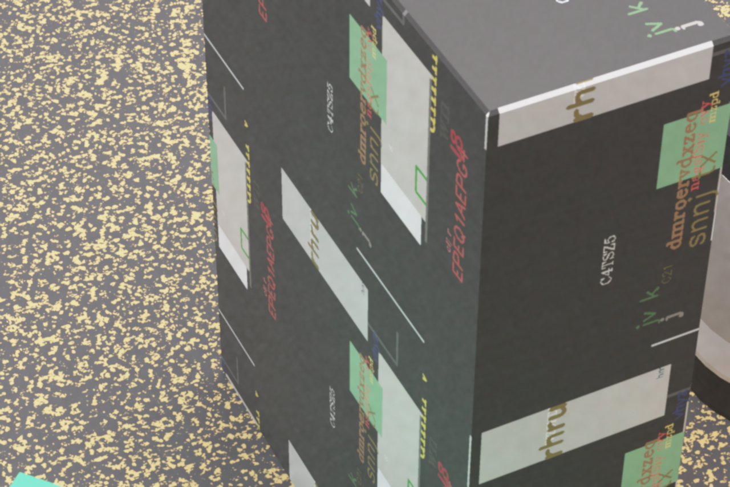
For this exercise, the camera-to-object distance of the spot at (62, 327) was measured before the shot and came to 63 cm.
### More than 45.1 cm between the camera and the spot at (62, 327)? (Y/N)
Y

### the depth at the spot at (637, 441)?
The distance between the lens and the spot at (637, 441) is 48.7 cm.

